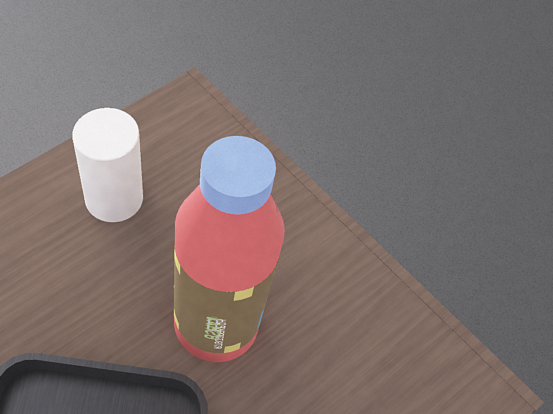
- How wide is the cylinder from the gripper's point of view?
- 3.6 centimetres
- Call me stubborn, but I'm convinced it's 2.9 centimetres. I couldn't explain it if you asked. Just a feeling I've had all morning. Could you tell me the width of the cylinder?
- 3.6 centimetres
